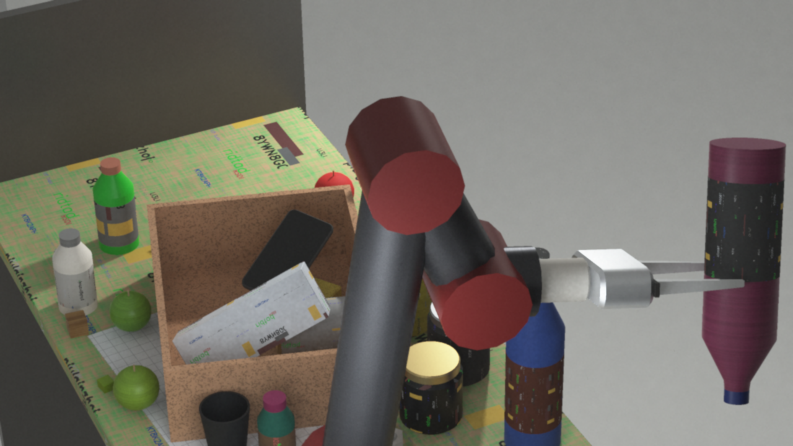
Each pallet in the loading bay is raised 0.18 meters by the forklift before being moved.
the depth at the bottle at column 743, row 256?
2.36 meters
